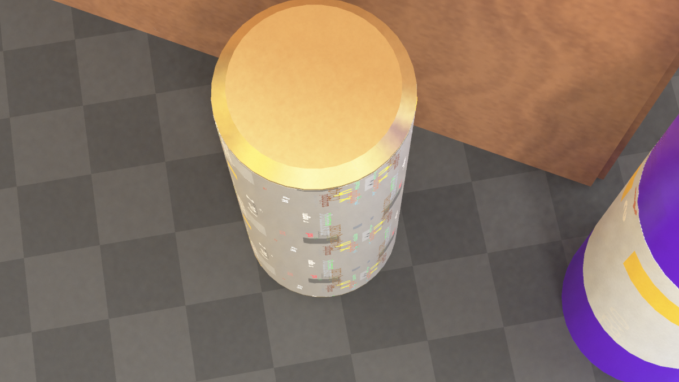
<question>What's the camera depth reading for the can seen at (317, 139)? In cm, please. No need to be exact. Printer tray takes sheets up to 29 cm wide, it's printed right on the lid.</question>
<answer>30 cm</answer>
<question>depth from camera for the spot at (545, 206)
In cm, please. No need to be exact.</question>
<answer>43 cm</answer>
